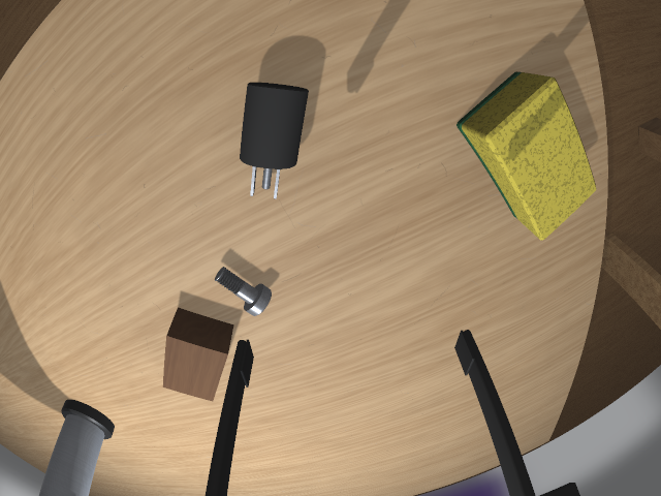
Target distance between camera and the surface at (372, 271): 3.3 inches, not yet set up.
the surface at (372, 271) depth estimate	9 inches.
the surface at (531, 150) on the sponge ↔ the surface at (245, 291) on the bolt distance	7.8 inches.
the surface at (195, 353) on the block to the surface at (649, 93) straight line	67.2 inches.
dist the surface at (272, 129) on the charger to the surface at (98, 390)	15.4 inches.
